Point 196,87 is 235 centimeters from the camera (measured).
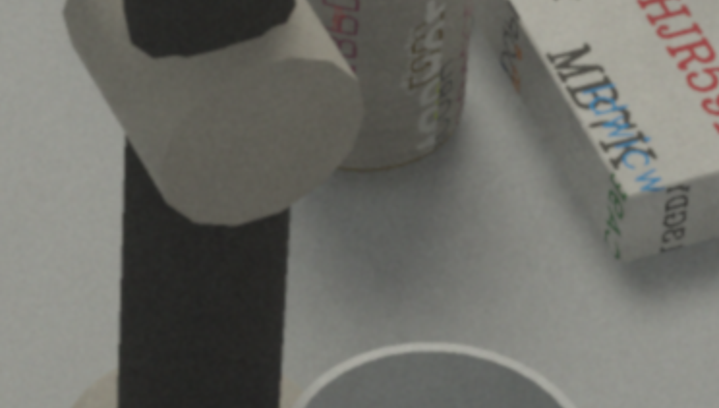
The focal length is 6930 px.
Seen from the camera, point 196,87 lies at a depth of 235 centimeters.
